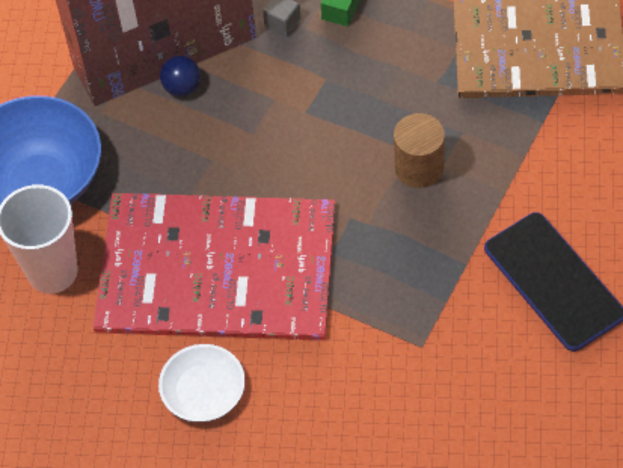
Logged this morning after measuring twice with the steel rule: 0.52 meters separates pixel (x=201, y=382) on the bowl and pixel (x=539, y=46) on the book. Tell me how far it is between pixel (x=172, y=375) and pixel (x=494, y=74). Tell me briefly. Straight line: 0.47 meters.
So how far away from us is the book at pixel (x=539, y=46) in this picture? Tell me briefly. 2.04 meters from the camera.
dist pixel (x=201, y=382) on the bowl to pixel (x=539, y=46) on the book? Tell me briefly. Using the given value, 0.52 meters.
